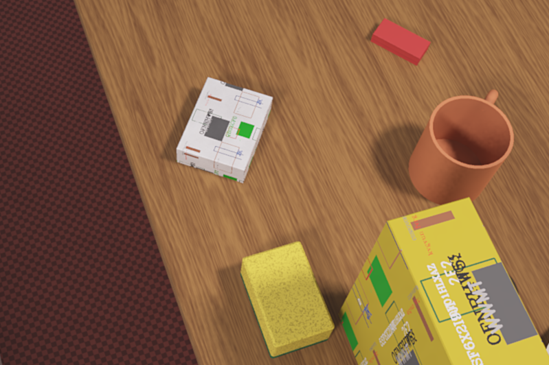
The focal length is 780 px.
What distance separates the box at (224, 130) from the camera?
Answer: Around 762 mm.
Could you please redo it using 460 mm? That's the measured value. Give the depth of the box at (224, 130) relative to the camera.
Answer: 460 mm.
